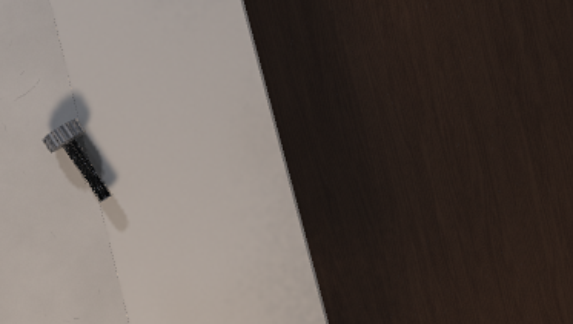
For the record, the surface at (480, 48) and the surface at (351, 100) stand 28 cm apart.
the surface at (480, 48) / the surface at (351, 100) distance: 28 cm.
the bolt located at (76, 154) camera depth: 34 cm.
